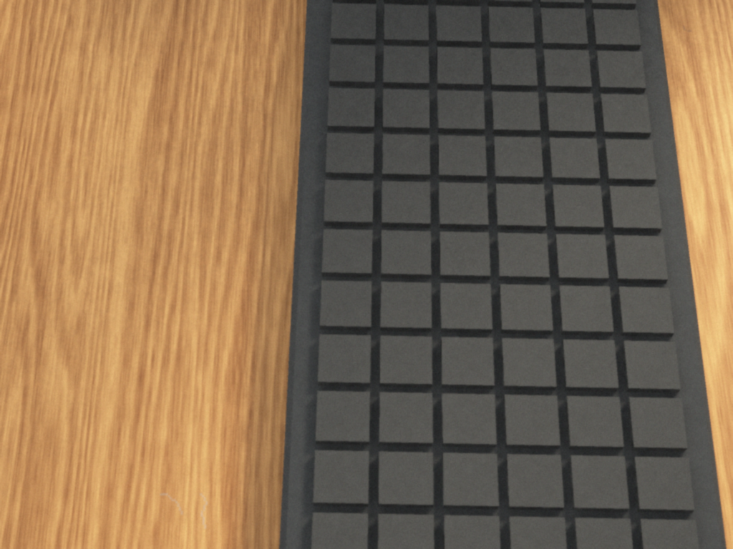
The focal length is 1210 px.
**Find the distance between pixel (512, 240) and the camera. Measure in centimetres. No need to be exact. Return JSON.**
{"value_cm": 39}

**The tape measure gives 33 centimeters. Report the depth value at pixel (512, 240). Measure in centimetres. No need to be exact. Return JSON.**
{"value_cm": 33}

